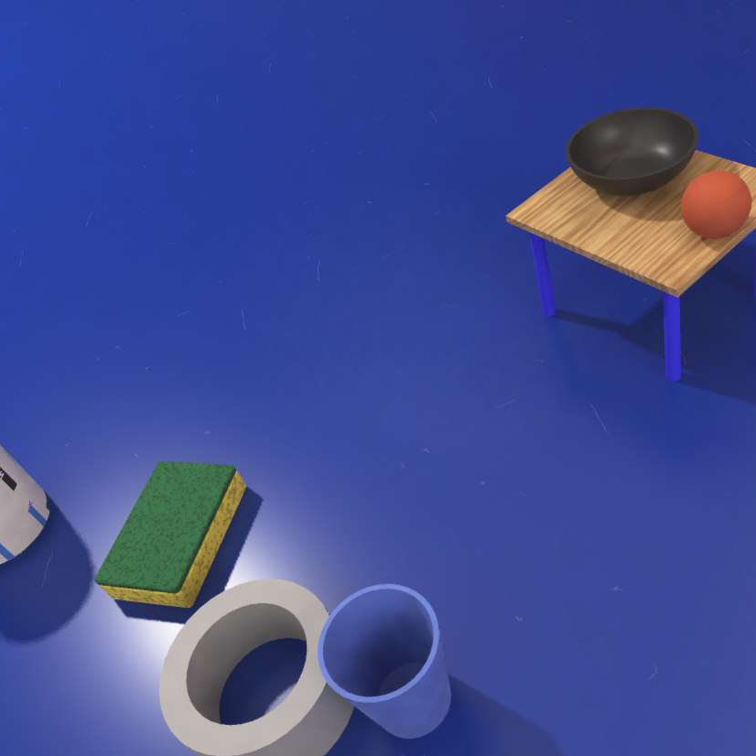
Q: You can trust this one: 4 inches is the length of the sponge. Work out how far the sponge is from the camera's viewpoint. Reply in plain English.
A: The sponge has a depth from the camera of 22 inches.
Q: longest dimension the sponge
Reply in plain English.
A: The true length of the sponge, not its pixel size, is 4 inches.
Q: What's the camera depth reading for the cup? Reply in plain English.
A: The distance from the camera to the cup is 18 inches.
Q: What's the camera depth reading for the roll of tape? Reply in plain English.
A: Along the camera's viewing axis, the roll of tape is 19 inches out.
